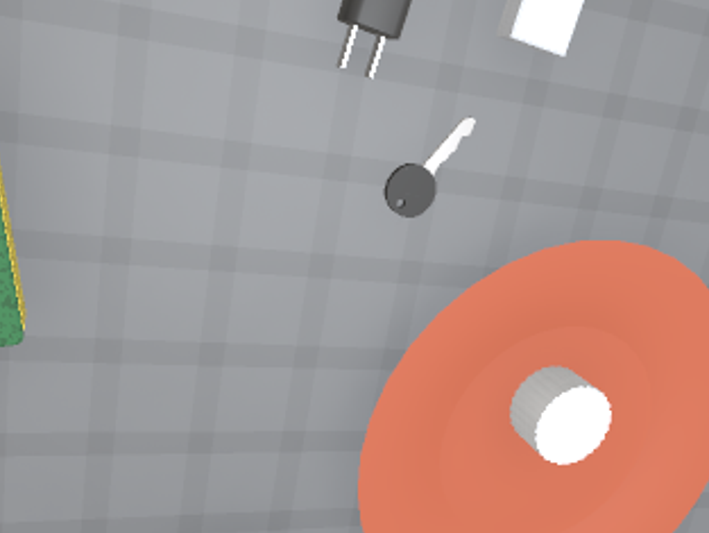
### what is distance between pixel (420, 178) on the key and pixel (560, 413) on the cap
A straight line from pixel (420, 178) on the key to pixel (560, 413) on the cap would be 13.9 cm long.

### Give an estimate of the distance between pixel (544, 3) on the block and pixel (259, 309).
Measured in 3D, the distance from pixel (544, 3) on the block to pixel (259, 309) is 17.8 cm.

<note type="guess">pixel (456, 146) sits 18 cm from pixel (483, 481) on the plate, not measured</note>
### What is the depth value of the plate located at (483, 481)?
The plate located at (483, 481) is at a depth of 41.7 cm.

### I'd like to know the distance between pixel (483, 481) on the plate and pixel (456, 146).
The 3D distance between pixel (483, 481) on the plate and pixel (456, 146) comes to 18.2 cm.

